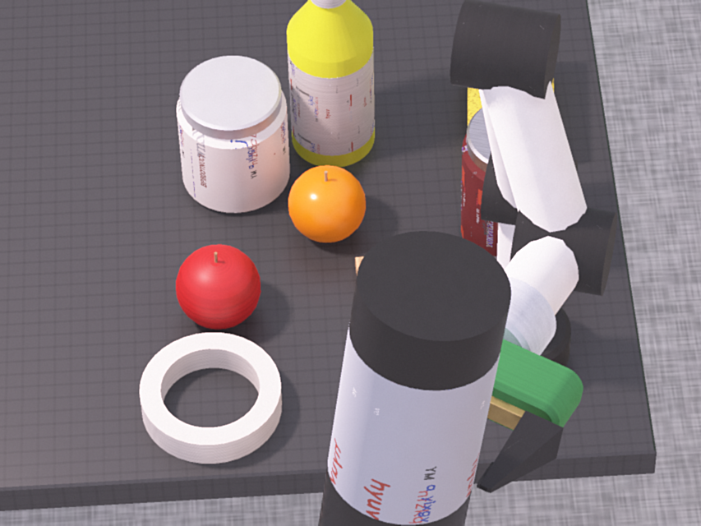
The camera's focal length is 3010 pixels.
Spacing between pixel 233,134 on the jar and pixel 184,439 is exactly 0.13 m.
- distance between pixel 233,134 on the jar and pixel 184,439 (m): 0.13
